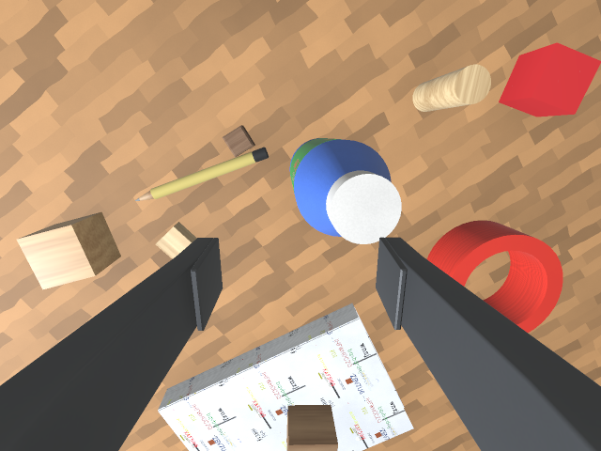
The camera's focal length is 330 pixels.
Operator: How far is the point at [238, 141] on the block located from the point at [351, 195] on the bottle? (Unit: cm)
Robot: approx. 16.2 centimetres
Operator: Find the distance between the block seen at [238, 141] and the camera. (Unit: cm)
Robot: approx. 26.7 centimetres
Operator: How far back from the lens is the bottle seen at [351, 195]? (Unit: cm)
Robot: approx. 13.3 centimetres
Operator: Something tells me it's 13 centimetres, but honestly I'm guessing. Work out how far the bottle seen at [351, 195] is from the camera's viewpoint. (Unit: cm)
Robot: approx. 13.3 centimetres
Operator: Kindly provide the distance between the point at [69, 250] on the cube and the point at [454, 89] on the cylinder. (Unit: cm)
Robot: approx. 30.8 centimetres
